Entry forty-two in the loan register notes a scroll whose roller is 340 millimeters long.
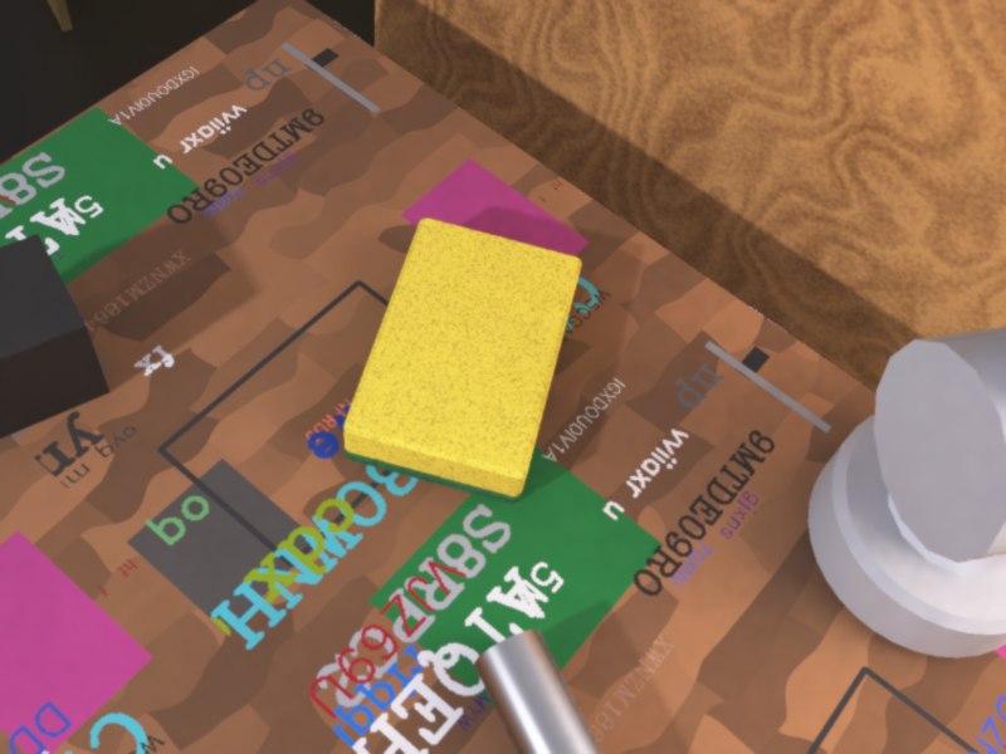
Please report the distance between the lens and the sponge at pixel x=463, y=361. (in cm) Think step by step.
True span ~ 7.2 cm
Opposite edges: (377, 335), (549, 382)
Span in pixels = sqrt((549 - 377)**2 + (382 - 335)**2) = 178 px
Focal length ~ 1130 px
Distance from the camera = focal length * true span / span in pixels = 1130 * 7.2 / 178 = 45.7 cm
